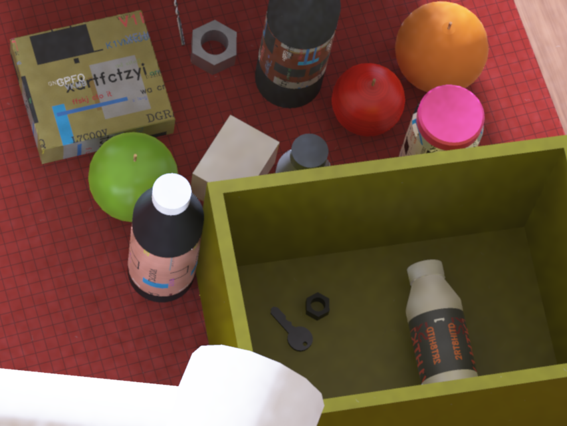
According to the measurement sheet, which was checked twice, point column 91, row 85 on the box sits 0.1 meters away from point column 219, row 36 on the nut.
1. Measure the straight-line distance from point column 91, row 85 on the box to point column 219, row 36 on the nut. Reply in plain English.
The stated value is 0.1 meters.
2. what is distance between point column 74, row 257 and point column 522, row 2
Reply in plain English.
1.02 meters
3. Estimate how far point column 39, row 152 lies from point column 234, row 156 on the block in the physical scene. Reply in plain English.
I get 0.13 meters.
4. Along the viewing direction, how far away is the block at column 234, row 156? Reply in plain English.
Depth: 1.54 meters.
